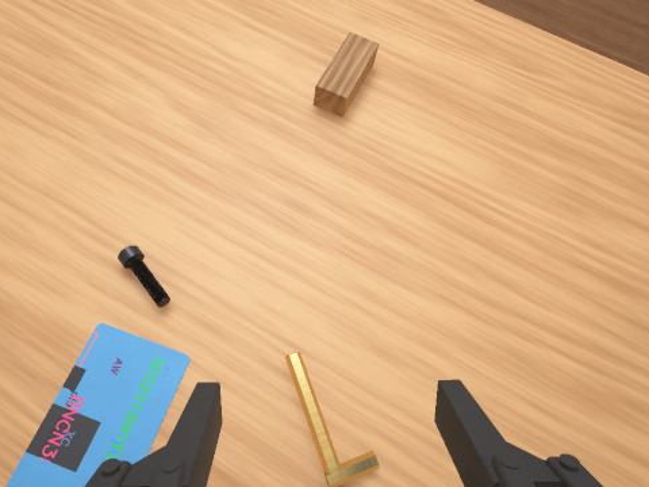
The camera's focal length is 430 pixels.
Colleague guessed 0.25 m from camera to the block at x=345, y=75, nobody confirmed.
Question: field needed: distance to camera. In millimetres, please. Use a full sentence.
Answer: The block at x=345, y=75 is at a depth of 291 millimeters.

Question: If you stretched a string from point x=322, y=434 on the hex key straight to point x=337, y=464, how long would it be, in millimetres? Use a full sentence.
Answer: Point x=322, y=434 on the hex key and point x=337, y=464 are 15 millimeters apart.

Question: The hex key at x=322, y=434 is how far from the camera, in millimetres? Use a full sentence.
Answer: The camera sees the hex key at x=322, y=434 at a depth of 207 millimeters.

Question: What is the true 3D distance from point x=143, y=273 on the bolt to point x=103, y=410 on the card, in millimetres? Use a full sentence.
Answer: From point x=143, y=273 on the bolt to point x=103, y=410 on the card it is 70 millimeters.

